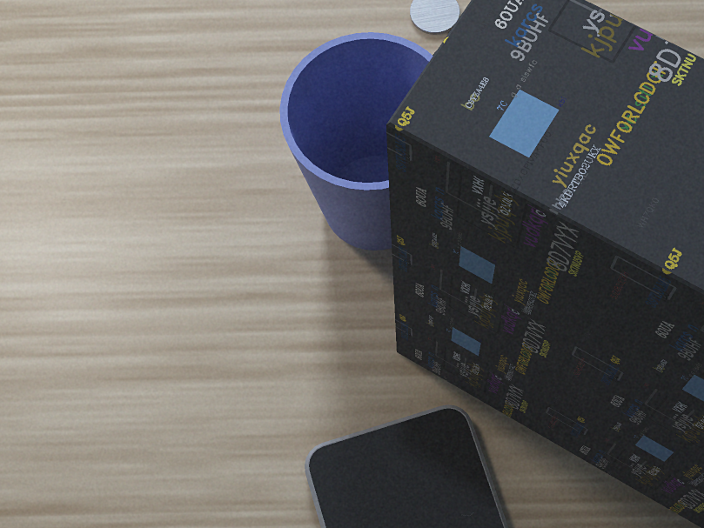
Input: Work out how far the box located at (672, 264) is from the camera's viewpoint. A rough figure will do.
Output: 29 centimeters
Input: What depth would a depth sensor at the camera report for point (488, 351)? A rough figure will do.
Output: 43 centimeters
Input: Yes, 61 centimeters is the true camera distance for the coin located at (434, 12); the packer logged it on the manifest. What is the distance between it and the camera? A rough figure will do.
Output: 61 centimeters
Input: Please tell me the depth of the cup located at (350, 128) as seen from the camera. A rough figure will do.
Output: 55 centimeters
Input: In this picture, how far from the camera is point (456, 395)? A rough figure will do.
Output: 54 centimeters
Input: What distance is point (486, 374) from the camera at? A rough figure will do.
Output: 49 centimeters
